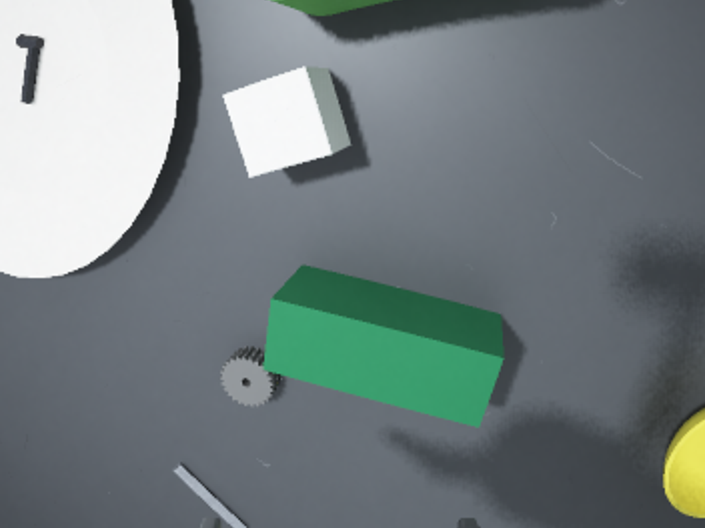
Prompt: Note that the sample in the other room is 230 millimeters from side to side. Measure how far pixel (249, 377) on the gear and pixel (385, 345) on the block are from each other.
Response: Approx. 106 millimeters

